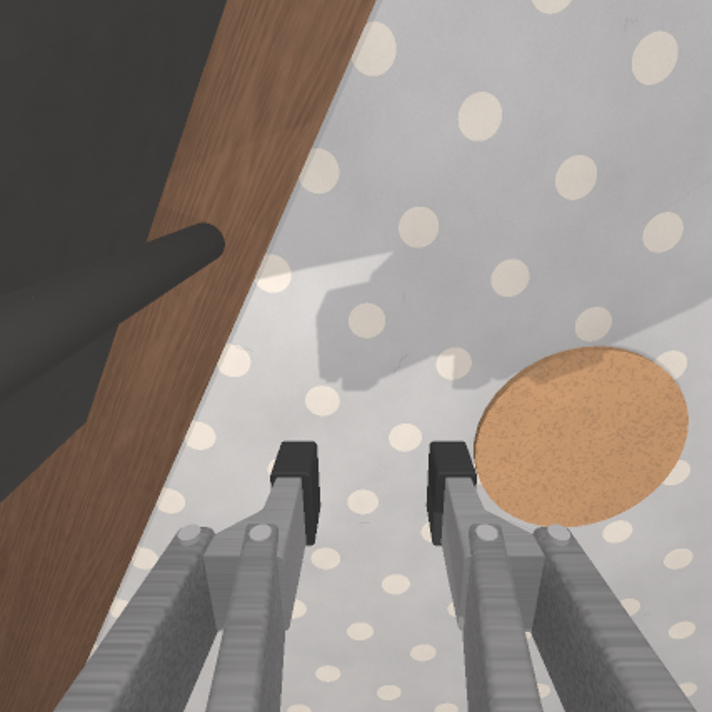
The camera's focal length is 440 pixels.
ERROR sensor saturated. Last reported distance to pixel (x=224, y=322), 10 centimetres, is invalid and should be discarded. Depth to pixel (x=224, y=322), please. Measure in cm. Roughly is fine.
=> 114 centimetres
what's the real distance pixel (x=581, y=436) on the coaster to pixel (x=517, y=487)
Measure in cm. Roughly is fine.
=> 4 centimetres
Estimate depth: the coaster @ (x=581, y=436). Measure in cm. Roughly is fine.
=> 20 centimetres
